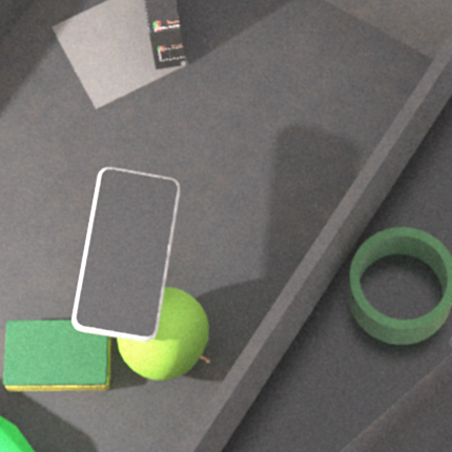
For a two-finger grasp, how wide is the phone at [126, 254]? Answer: 0.07 meters
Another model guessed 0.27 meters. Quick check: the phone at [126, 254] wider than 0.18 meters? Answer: Nope
